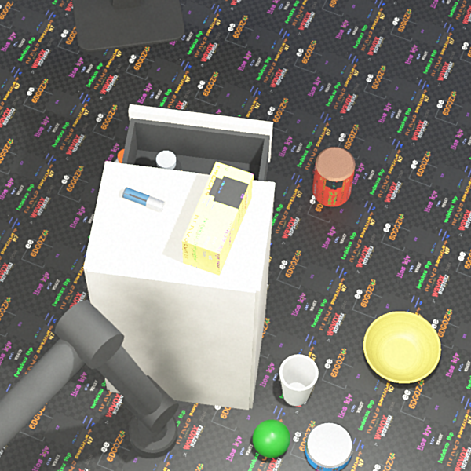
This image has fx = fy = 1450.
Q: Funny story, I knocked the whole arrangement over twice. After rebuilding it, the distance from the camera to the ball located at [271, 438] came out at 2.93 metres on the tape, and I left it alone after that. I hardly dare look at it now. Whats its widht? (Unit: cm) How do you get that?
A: Depth = 293.0 cm (given)
Edge pixels: (253, 438), (290, 438)
Apparent span = 290 - 253 = 37 px
True span = depth * apparent span / focal length = 293.0 * 37 / 1450 = 7.5 cm
